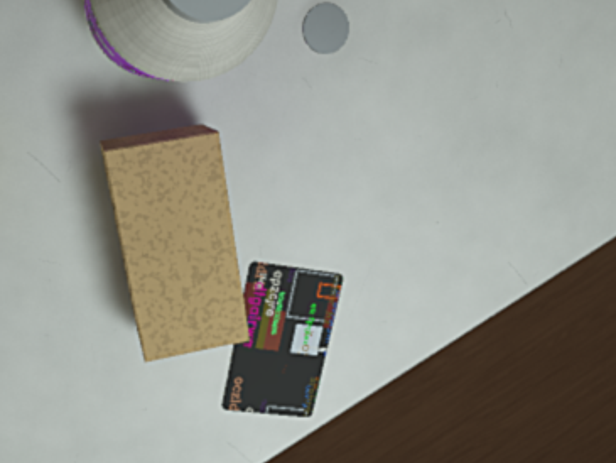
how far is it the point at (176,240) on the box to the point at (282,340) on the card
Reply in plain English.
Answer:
Just about 10 centimetres.
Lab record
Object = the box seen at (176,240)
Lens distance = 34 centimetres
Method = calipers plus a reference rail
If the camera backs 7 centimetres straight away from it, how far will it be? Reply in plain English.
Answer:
That comes to 41 centimetres.
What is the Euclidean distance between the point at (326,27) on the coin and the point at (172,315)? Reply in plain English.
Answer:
16 centimetres
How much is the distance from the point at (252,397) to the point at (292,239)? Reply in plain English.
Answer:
Straight line: 9 centimetres.
